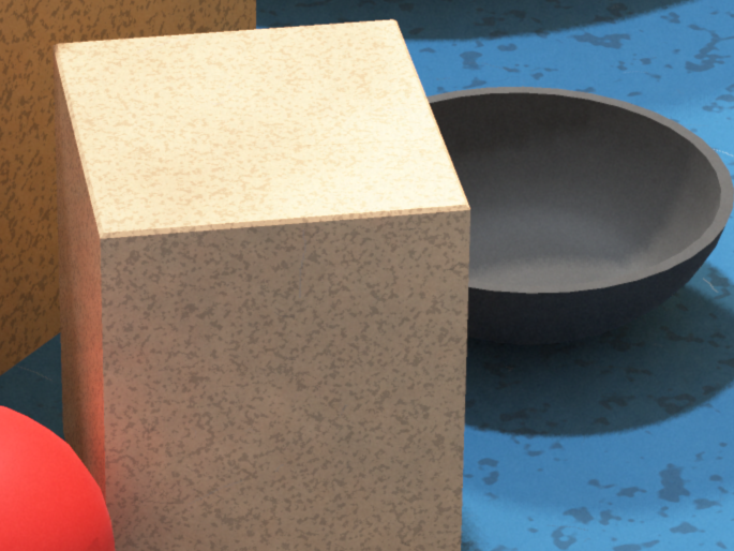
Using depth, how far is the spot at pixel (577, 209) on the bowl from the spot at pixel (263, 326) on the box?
7.3 inches.
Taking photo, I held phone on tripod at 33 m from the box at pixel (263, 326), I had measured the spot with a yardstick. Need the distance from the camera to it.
Roughly 33.2 inches. The 33 m figure must have the wrong number or unit.
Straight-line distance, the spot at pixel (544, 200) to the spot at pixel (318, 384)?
6.9 inches.
